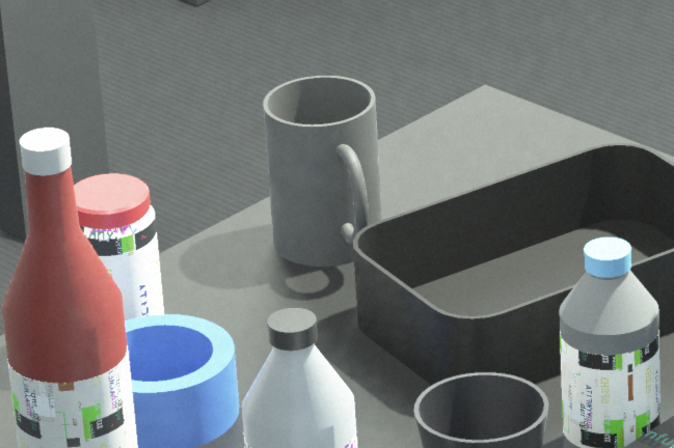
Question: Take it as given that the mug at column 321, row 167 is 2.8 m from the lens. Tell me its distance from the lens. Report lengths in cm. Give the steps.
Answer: Depth = 280.0 cm (from the question)
Answer: 280.0 cm
